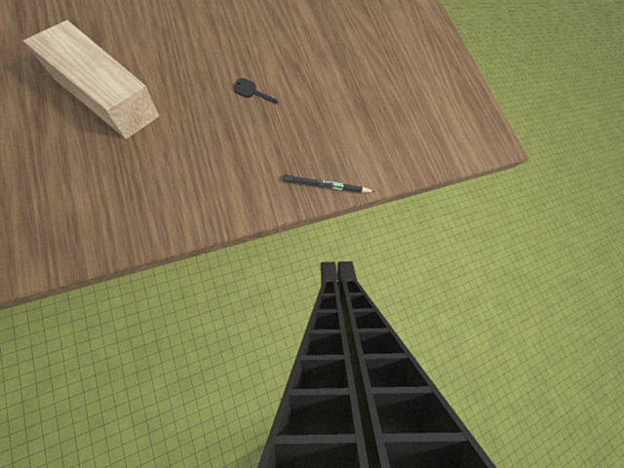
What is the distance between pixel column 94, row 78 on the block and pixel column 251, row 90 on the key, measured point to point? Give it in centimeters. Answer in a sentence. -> That's roughly 15.7 cm.
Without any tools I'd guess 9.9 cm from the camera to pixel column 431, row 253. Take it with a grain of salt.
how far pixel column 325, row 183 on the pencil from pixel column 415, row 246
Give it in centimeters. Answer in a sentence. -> My estimate is 95.8 cm.
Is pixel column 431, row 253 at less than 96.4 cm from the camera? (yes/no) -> no
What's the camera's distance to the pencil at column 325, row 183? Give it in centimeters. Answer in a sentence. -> I'd estimate 31.6 cm.
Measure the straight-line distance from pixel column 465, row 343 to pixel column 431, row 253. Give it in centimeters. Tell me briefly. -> Roughly 38.1 cm in a straight line.
